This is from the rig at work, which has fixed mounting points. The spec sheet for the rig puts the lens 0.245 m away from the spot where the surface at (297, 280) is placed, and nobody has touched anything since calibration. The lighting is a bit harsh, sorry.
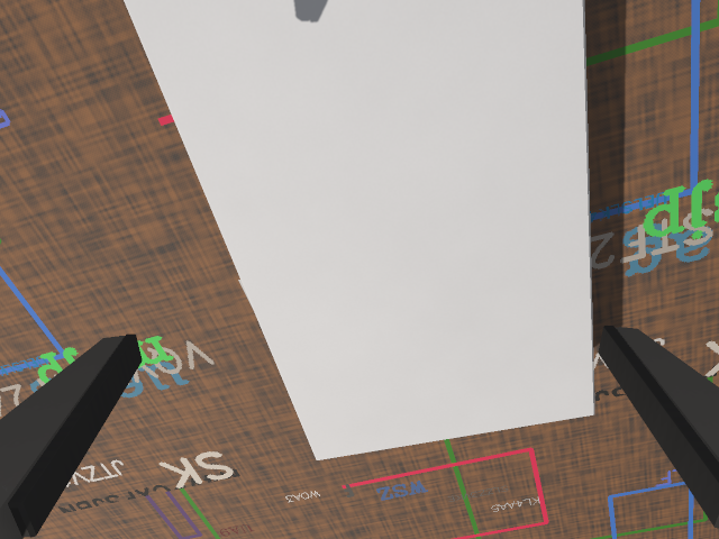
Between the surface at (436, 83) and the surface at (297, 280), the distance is 0.102 m.
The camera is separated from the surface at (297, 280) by 0.245 m.
